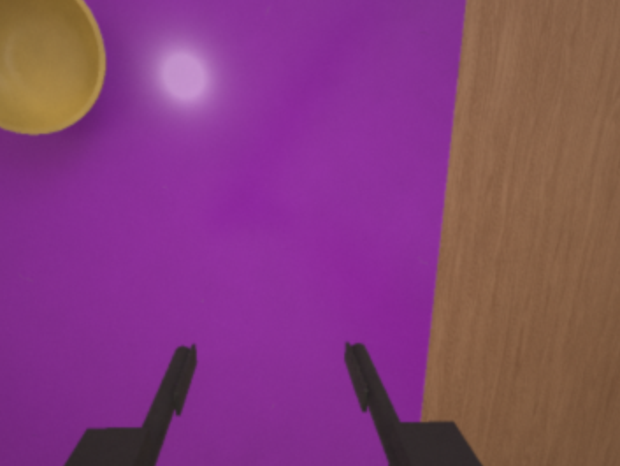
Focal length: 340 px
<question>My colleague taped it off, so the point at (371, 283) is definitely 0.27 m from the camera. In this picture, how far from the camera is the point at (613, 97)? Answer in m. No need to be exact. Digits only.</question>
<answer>1</answer>
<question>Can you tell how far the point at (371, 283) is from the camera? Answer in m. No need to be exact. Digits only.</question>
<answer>0.27</answer>
